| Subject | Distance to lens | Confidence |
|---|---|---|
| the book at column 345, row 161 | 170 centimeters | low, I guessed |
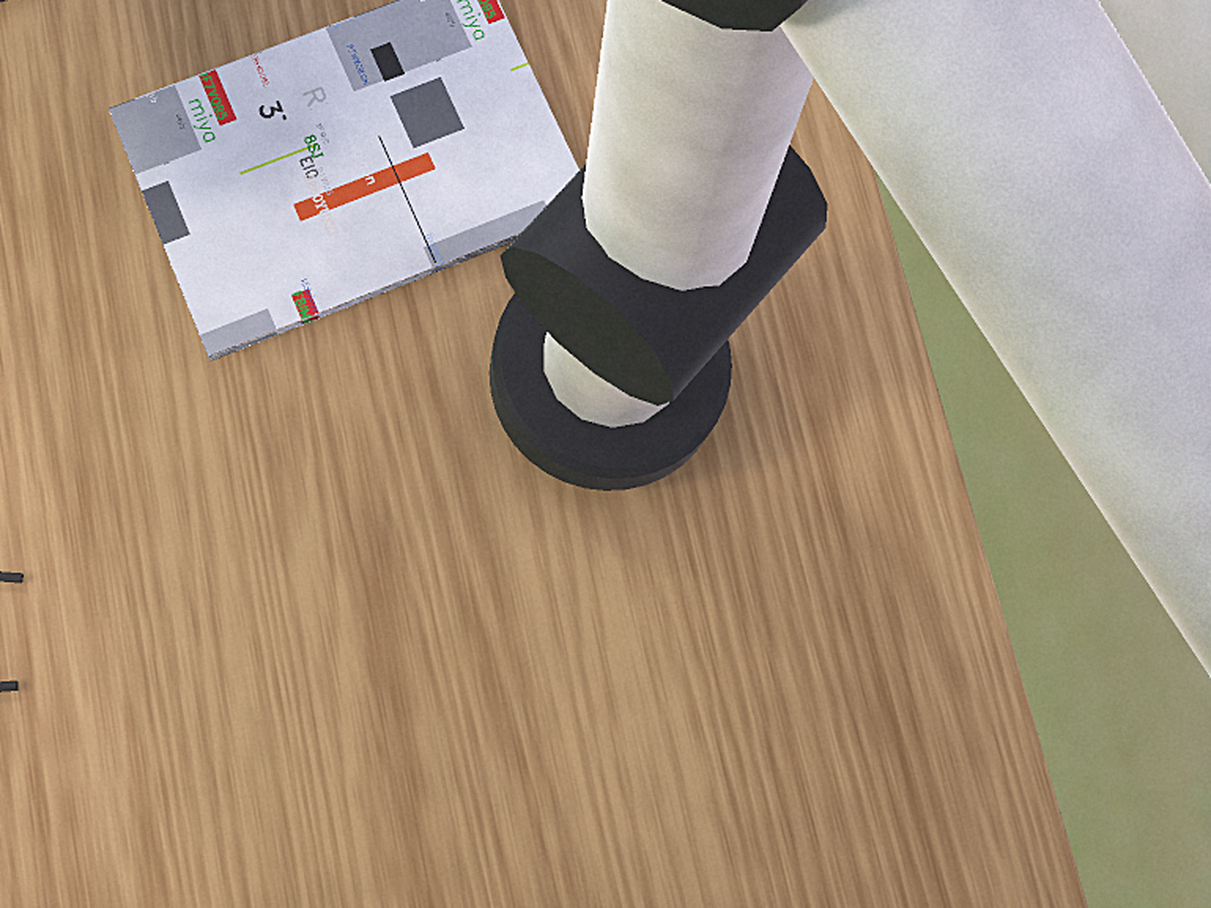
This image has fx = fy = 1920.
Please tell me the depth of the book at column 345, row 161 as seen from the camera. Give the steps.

Real size ≈ 13.8 cm
Endpoints: (303, 36), (401, 285)
Apparent size = √((401 − 303)² + (285 − 36)²) = 268 px
Depth = focal length × real size ÷ apparent size = 1920 × 13.8 ÷ 268 = 98.9 cm
